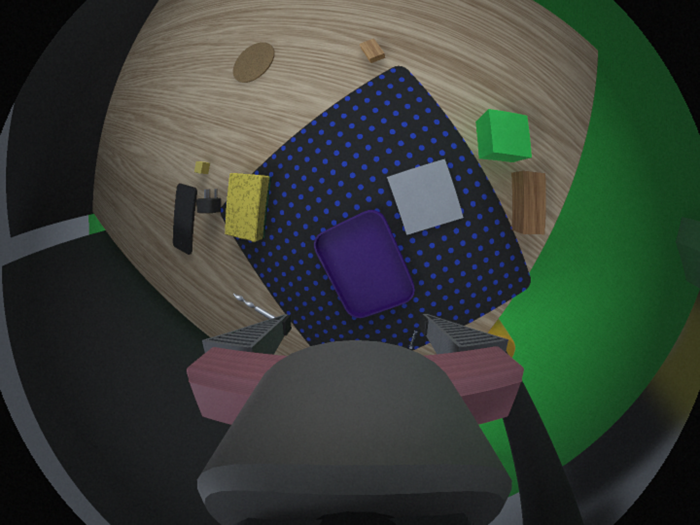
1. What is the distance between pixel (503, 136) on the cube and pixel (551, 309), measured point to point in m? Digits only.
1.476
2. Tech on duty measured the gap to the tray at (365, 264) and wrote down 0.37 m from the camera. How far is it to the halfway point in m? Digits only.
0.185
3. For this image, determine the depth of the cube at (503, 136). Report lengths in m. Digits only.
0.22
